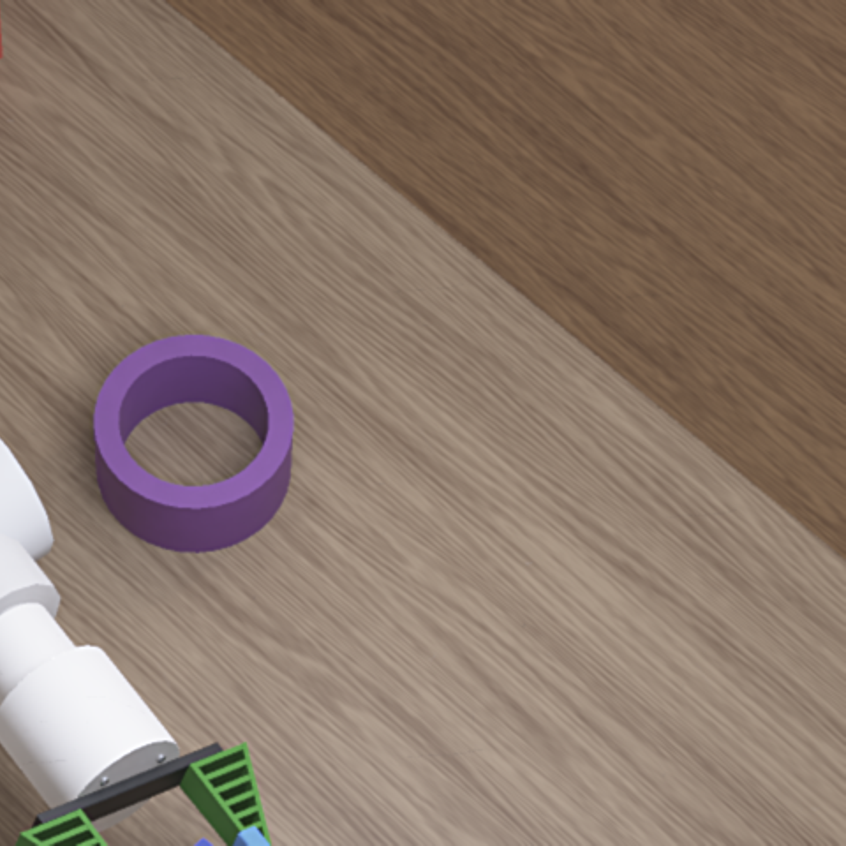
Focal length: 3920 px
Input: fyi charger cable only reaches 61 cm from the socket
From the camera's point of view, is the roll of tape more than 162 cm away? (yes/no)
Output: yes
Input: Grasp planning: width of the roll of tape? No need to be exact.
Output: ~10 cm
